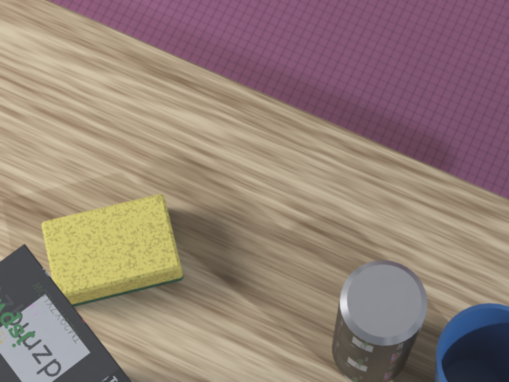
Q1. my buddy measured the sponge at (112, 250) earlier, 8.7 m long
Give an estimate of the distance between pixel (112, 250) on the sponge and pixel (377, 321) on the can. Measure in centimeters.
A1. Approx. 21.5 cm.

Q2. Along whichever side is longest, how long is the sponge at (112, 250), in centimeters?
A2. 8.7 m can't be right. It looks like about 8.7 cm.

